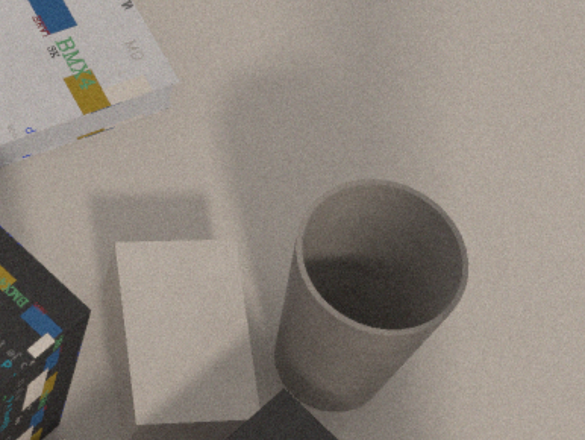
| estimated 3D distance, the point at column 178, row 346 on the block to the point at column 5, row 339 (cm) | 13 |
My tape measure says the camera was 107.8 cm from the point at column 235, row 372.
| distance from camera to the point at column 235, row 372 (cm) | 107.8 |
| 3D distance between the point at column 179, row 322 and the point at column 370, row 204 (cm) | 11.1 |
